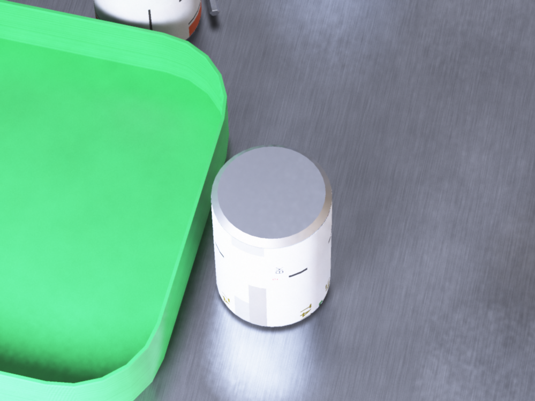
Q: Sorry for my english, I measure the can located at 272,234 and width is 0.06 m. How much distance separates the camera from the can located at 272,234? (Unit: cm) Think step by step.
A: True size = 6.0 cm (from the question)
Endpoints: (213, 239), (331, 231)
Apparent size = √((331 - 213)² + (239 - 231)²) = 118 px
Focal length ≈ 2240 px
Depth = focal length · true size / apparent size = 2240 · 6.0 / 118 = 113.9 cm
